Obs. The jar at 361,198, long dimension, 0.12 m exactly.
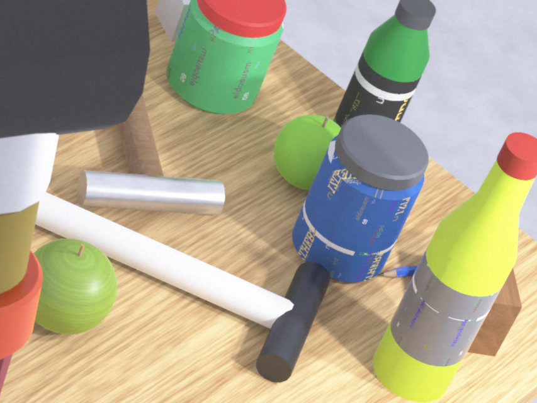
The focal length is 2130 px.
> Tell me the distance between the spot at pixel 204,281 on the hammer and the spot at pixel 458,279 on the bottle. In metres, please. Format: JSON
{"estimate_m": 0.19}
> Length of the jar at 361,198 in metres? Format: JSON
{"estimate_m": 0.12}
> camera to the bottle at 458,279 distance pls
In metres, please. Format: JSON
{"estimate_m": 1.44}
